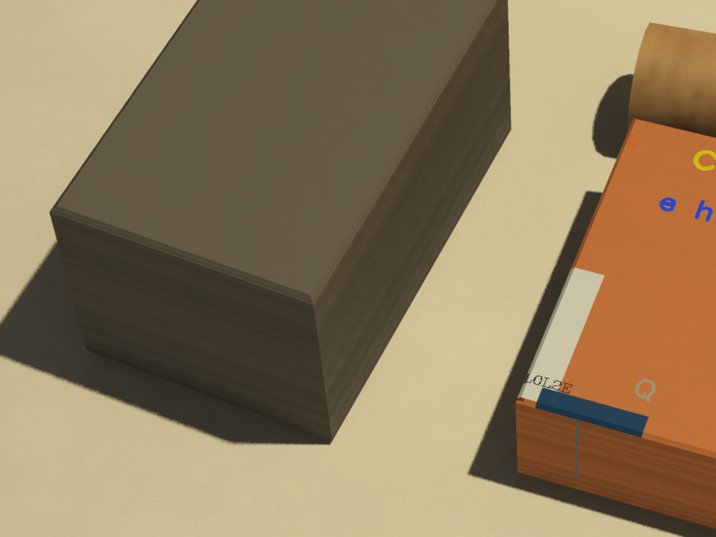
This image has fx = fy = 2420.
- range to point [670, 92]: 52 cm
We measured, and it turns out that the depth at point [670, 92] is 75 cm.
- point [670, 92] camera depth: 75 cm
